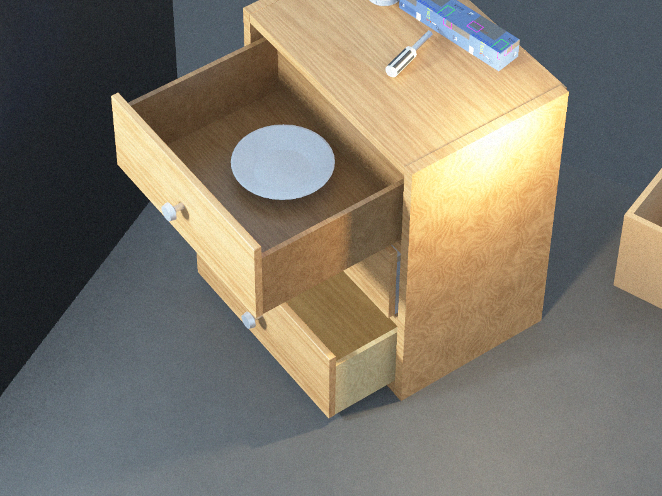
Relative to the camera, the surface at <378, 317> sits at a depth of 3.6 m.
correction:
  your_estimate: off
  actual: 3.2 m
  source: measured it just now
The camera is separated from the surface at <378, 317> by 3.2 m.
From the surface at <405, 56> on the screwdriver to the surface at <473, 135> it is 0.15 m.
